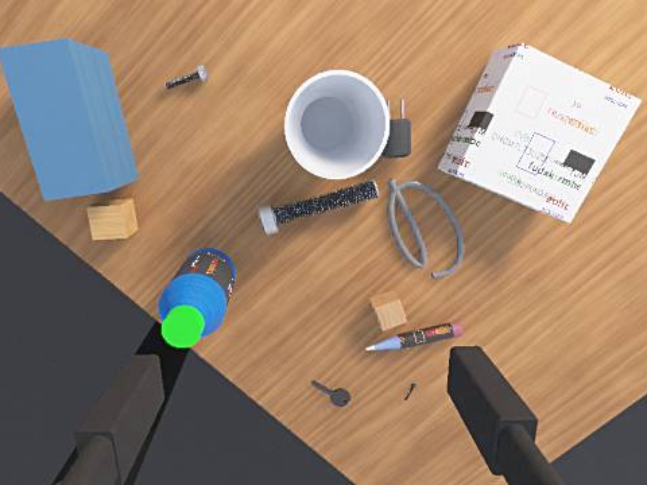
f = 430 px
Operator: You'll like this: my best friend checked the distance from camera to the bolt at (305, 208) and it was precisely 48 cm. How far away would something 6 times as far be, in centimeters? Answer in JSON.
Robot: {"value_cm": 288}
